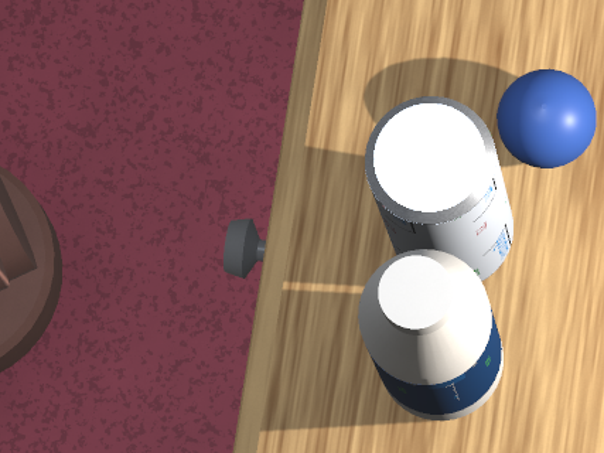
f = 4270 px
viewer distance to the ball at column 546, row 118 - 5.9 feet.
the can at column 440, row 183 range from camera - 5.6 feet.
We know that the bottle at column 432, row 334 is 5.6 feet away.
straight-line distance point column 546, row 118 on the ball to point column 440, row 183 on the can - 0.4 feet.
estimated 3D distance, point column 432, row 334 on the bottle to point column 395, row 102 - 0.6 feet.
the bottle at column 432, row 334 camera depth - 5.6 feet.
